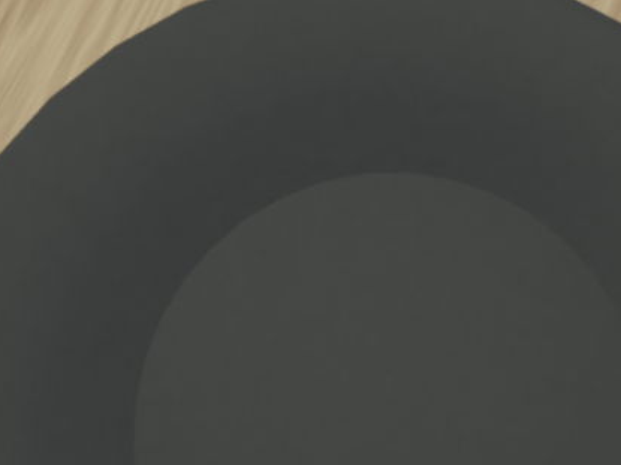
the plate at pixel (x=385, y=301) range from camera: 0.19 meters
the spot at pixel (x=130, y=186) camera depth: 0.19 meters
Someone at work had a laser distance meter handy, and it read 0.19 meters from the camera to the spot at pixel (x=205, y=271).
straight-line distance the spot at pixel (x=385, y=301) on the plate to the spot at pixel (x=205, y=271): 0.04 meters
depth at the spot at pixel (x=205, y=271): 0.19 meters
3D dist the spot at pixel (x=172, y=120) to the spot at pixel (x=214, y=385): 0.05 meters
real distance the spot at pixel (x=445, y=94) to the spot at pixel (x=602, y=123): 0.03 meters
